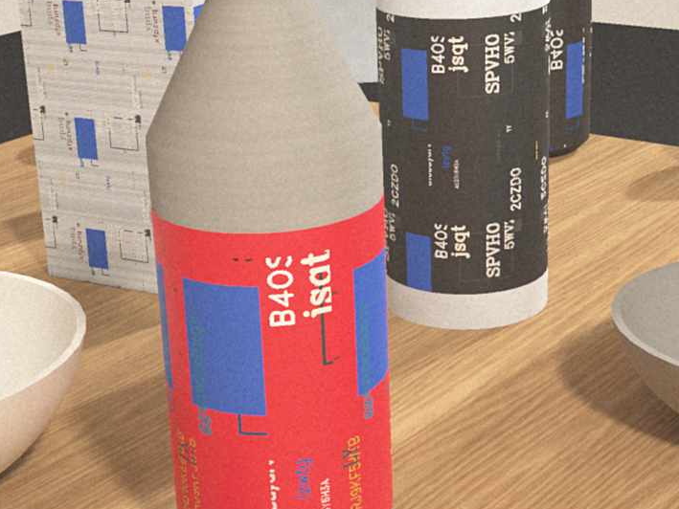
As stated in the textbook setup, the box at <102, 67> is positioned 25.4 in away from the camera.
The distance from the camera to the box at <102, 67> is 25.4 in.
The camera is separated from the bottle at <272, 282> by 15.8 in.
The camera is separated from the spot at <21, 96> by 204.6 in.
